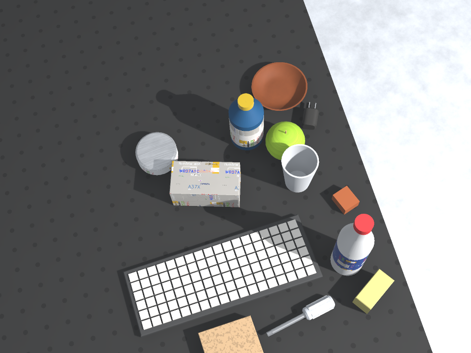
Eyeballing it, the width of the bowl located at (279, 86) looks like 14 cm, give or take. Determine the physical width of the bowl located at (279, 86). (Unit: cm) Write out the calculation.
Depth ≈ 139.7 cm
Edges: (251, 86), (307, 86)
Size in the image = 307 − 251 = 56 px
Focal length ≈ 670 px
Real size = depth × size in the image ÷ focal length = 139.7 × 56 ÷ 670 = 11.7 cm
